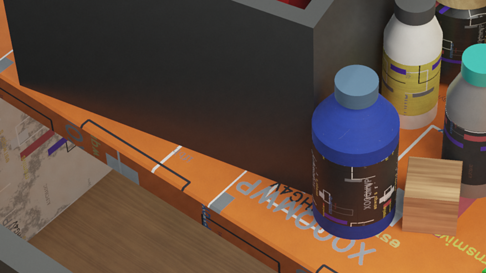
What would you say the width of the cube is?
39 millimetres.
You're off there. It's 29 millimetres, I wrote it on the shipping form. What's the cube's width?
29 millimetres.
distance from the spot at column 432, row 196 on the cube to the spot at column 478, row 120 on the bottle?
47 millimetres.
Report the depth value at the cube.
868 millimetres.
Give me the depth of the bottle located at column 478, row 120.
859 millimetres.
